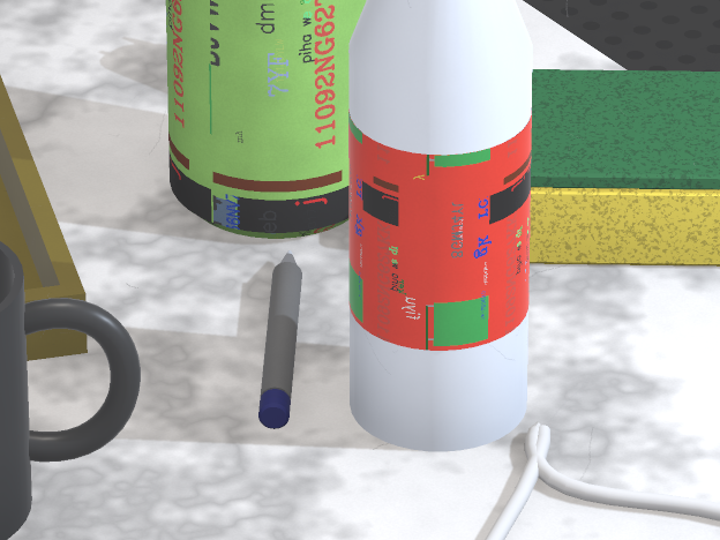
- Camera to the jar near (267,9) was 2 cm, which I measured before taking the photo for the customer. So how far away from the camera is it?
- 2 cm can't be right. It looks like about 2 meters.
